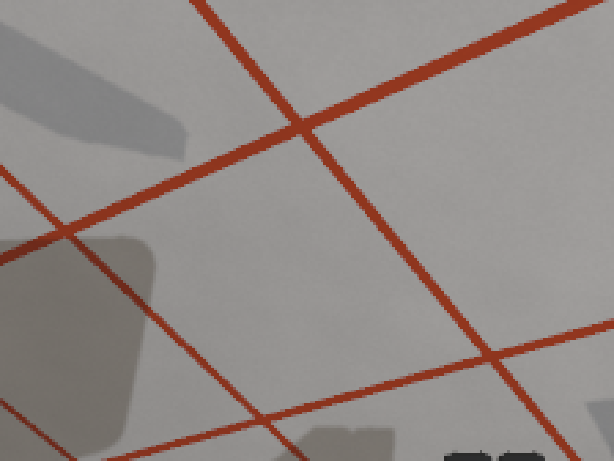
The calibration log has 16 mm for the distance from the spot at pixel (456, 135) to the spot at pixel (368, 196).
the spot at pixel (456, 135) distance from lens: 115 mm
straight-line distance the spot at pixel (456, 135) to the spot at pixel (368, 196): 16 mm
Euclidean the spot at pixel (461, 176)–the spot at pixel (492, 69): 16 mm
